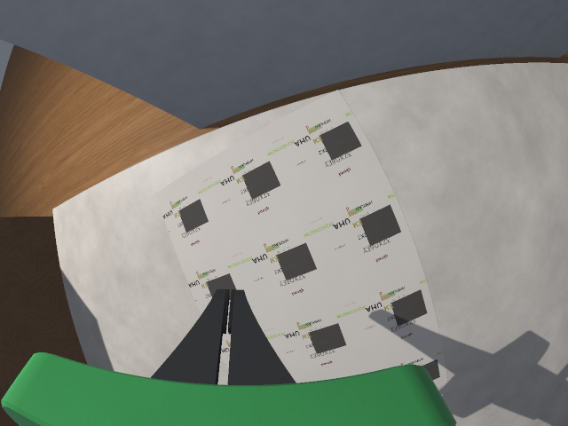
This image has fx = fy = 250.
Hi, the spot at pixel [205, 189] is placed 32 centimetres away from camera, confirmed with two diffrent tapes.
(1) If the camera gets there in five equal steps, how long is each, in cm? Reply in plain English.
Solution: That comes to 6.4 centimetres.
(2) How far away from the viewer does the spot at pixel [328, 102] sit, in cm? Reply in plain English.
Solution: Depth: 28.3 centimetres.
